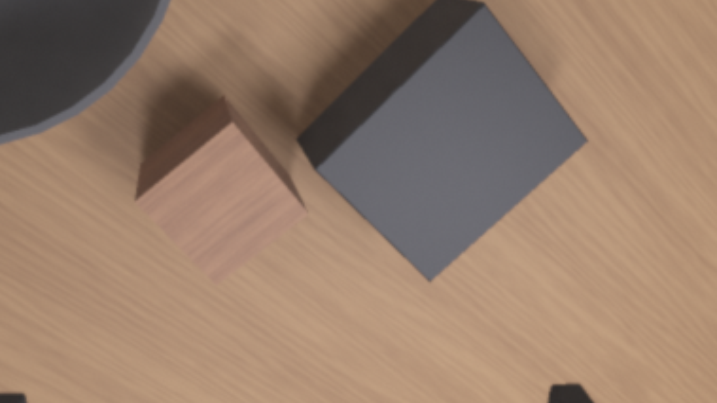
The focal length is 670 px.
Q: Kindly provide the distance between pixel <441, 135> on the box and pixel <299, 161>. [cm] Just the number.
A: 7.2
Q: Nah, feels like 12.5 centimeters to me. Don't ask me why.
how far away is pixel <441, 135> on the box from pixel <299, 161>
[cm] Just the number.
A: 7.2
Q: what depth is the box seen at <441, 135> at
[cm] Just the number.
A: 27.9
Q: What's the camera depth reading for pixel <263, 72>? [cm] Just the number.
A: 29.8
